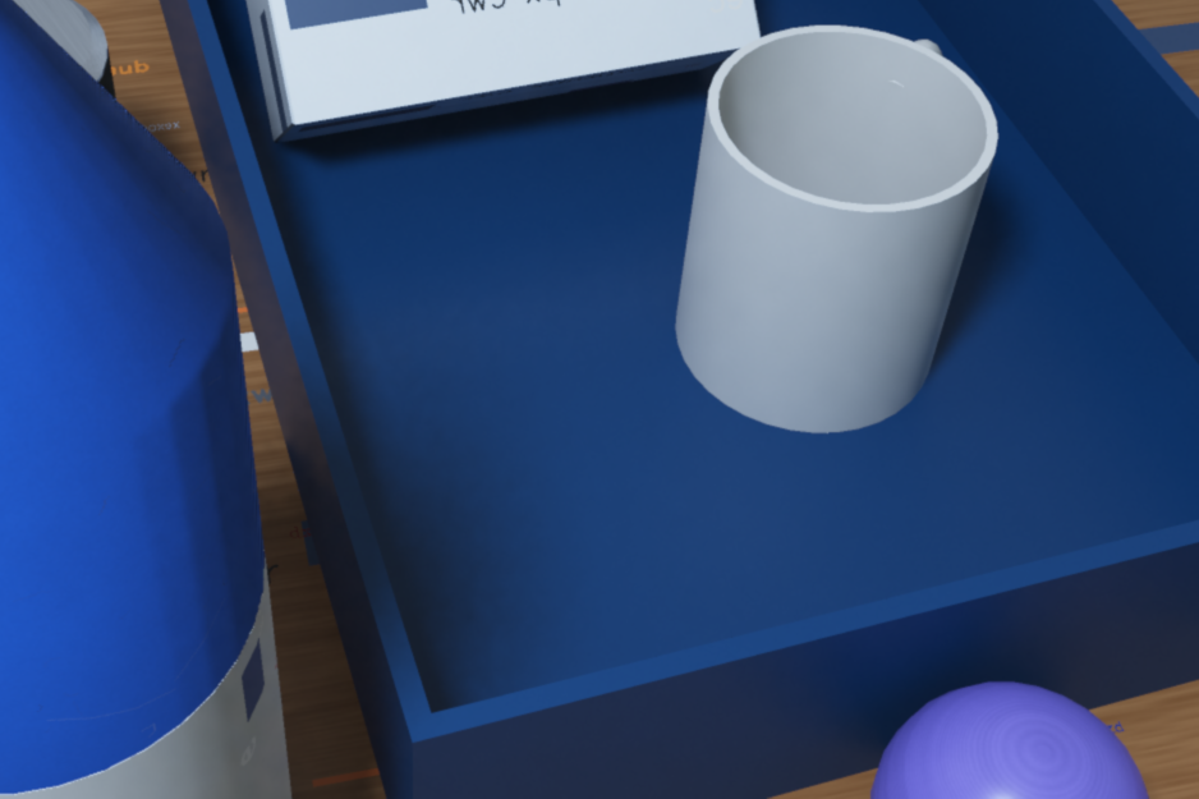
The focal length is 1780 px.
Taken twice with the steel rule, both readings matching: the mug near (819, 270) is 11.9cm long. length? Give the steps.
True span = 11.9 cm (from the question)
So the length is 11.9 cm.
